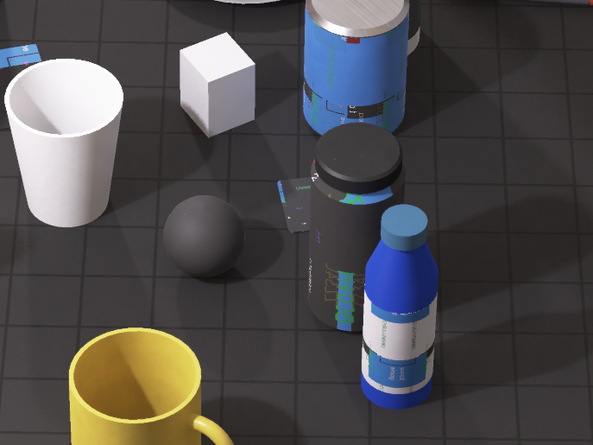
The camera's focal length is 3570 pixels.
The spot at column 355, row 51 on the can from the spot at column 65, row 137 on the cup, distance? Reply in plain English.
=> Straight-line distance, the spot at column 355, row 51 on the can to the spot at column 65, row 137 on the cup: 22 cm.
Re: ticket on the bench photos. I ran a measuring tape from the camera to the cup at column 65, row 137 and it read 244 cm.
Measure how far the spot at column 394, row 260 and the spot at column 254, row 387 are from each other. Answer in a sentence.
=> The distance from the spot at column 394, row 260 to the spot at column 254, row 387 is 16 cm.
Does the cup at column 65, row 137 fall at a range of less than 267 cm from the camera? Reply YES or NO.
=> YES.
